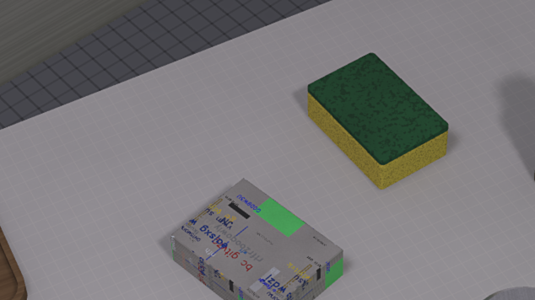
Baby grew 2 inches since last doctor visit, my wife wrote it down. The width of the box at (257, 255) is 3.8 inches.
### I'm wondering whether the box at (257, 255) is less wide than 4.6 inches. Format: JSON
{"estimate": true}

